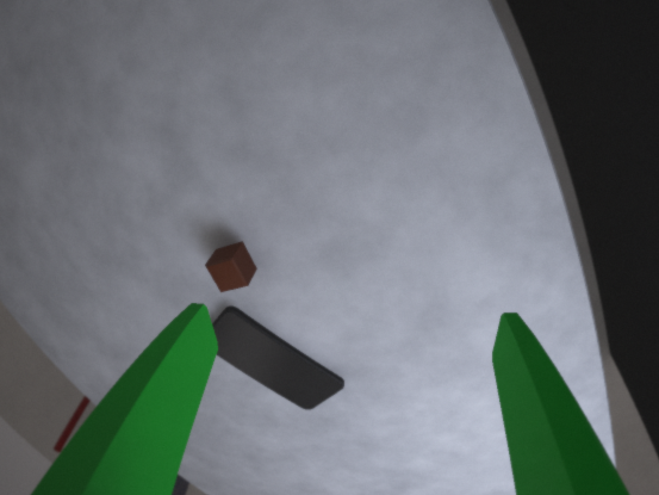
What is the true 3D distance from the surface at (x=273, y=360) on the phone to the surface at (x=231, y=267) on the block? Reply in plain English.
Estimated: 12.3 cm.

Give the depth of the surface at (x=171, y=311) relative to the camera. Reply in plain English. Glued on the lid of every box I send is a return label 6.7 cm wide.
Maybe 39.3 cm.

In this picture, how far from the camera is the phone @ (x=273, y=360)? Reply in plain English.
Close to 39.2 cm.

